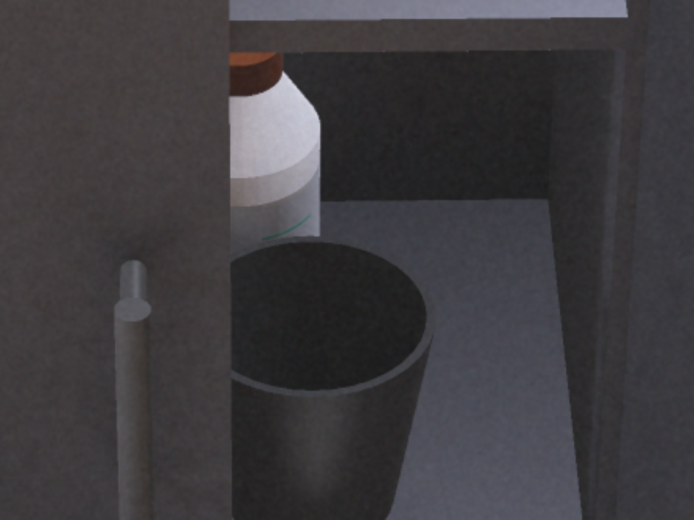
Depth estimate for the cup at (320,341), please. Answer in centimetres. about 151 centimetres
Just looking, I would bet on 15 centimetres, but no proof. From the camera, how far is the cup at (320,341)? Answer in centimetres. about 151 centimetres
